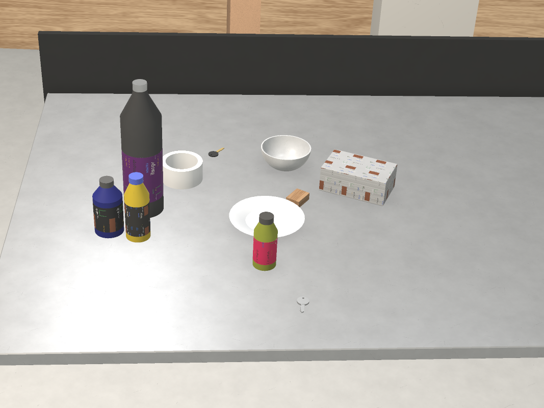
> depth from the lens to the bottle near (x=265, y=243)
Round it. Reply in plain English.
The depth at the bottle near (x=265, y=243) is 1.9 m.
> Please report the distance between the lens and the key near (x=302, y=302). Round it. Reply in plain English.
The z-distance from the camera to the key near (x=302, y=302) is 1.9 m.
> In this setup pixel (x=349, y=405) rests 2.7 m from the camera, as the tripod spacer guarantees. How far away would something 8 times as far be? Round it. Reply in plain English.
That would be 21.6 m.
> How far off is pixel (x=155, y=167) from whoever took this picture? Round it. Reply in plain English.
The range from the camera to pixel (x=155, y=167) is 2 m.
